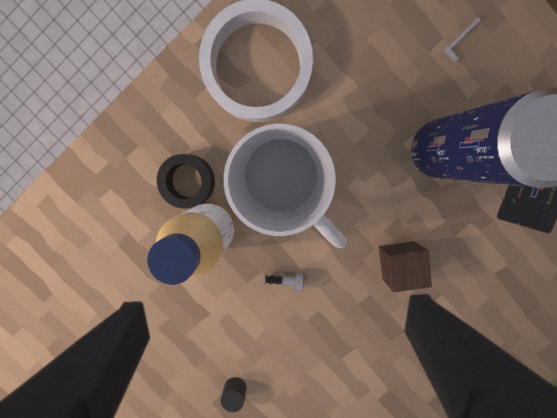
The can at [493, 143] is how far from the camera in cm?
about 18.5 cm
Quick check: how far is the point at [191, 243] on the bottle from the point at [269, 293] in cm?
about 14.2 cm
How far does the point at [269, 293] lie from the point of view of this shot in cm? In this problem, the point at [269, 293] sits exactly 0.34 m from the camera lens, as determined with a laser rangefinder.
34 cm
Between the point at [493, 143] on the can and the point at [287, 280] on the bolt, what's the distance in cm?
about 20.4 cm
